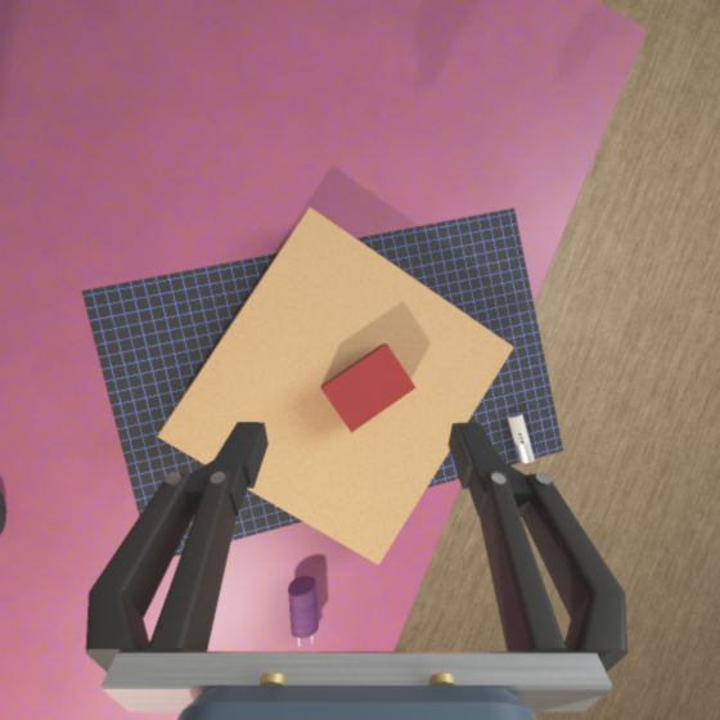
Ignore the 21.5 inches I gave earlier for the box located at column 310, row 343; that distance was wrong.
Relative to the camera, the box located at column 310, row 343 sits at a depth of 11.2 inches.
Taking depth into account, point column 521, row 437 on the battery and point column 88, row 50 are 21.8 inches apart.
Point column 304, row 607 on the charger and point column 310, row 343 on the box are 9.6 inches apart.
